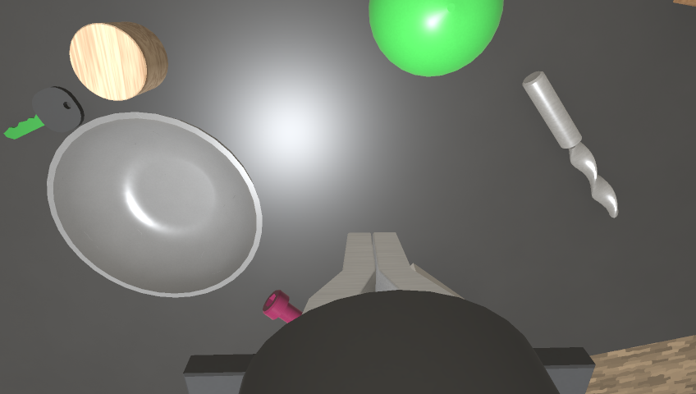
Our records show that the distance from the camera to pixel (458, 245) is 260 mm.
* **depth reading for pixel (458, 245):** 260 mm
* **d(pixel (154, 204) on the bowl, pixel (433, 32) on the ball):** 188 mm
